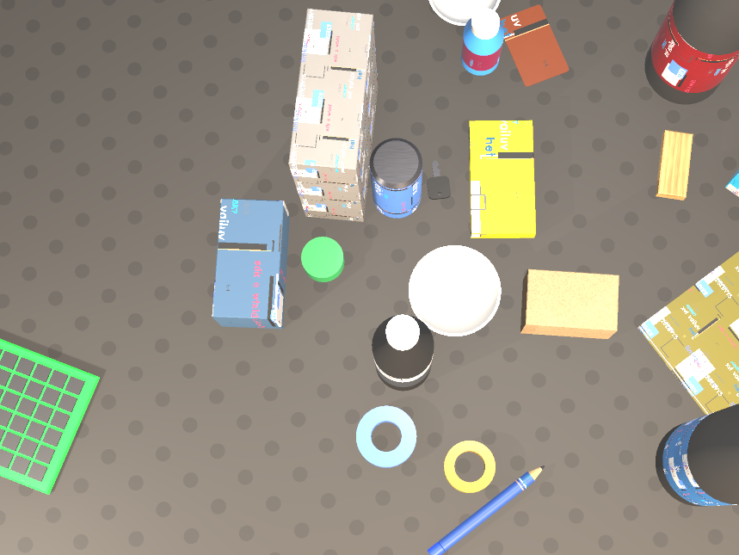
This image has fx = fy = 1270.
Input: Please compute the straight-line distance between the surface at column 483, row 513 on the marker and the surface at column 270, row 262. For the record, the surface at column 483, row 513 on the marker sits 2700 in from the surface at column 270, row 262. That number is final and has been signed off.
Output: That 2700 in doesn't fit this picture. I'd estimate 13.4 in.
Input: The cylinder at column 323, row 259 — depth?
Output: Roughly 53.6 in from the viewpoint.
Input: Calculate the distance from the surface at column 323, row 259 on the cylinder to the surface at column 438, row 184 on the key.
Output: Roughly 6 in.
